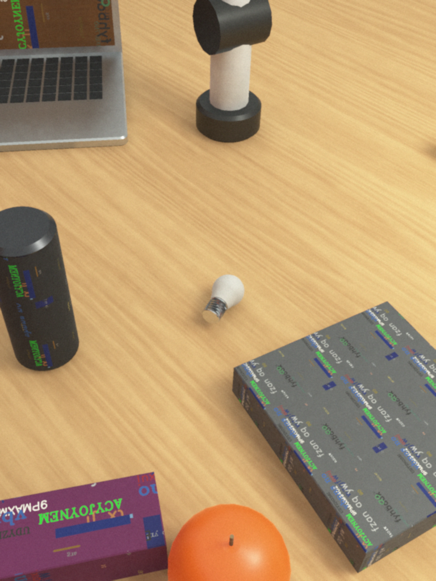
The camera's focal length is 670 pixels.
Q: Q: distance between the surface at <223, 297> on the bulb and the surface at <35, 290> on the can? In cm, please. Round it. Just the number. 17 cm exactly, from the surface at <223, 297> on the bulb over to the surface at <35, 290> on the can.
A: 17
